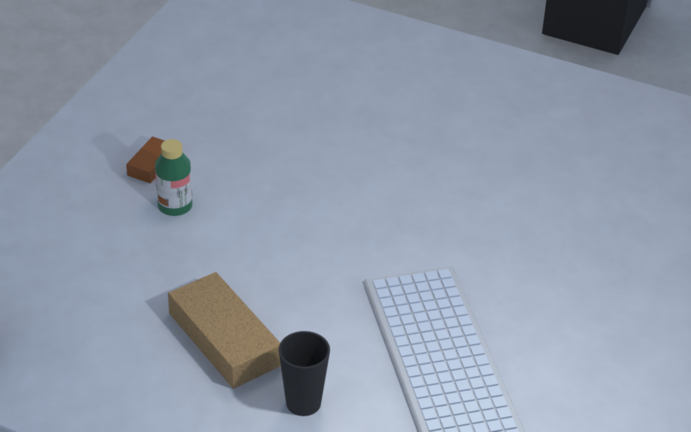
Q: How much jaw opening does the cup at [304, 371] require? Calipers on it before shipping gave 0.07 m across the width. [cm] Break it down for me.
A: Real size = 7.0 cm (as stated)
There's nothing to calculate: the width is 7.0 cm.
